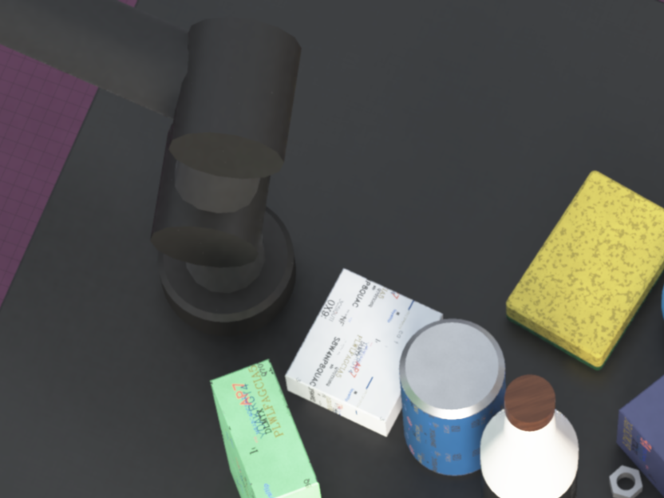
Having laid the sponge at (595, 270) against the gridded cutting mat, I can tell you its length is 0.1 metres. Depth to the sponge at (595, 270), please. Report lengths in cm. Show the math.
Actual span ≈ 10.0 cm (as stated)
Edges: (548, 343), (642, 197)
Span in pixels = sqrt((642 - 548)^2 + (343 - 197)^2) = 174 px
Focal length ≈ 3860 px
Distance from the camera = focal length * actual span / span in pixels = 3860 * 10.0 / 174 = 221.8 cm
